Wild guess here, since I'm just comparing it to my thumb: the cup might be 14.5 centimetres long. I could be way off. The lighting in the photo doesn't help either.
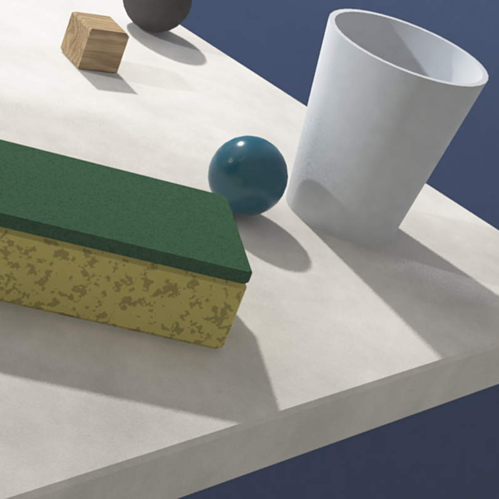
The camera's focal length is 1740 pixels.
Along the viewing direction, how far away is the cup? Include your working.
Actual size ≈ 12.1 cm
Edges: (333, 235), (417, 26)
Apparent size = √((417 − 333)² + (235 − 26)²) = 225 px
Depth = focal length × actual size ÷ apparent size = 1740 × 12.1 ÷ 225 = 93.6 cm
